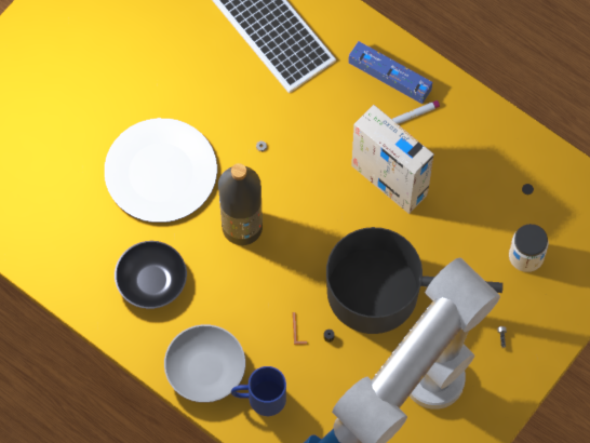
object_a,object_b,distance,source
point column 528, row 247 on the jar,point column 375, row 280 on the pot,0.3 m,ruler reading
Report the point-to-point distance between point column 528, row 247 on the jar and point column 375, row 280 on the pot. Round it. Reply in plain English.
Between point column 528, row 247 on the jar and point column 375, row 280 on the pot, the distance is 0.3 m.
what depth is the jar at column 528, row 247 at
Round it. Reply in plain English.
Relative to the camera, the jar at column 528, row 247 sits at a depth of 4 m.
